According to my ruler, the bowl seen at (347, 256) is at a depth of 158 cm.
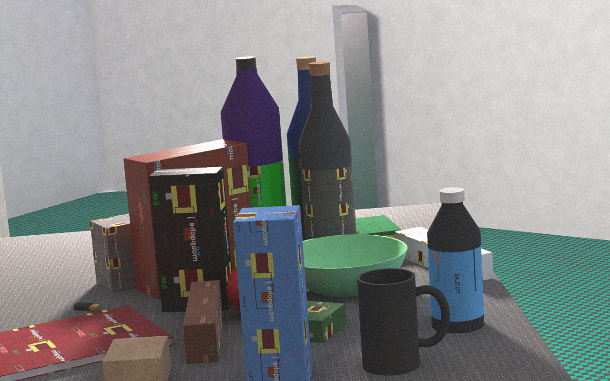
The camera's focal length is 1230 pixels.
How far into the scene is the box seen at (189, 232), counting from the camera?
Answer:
145 cm
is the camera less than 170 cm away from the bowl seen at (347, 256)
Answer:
yep
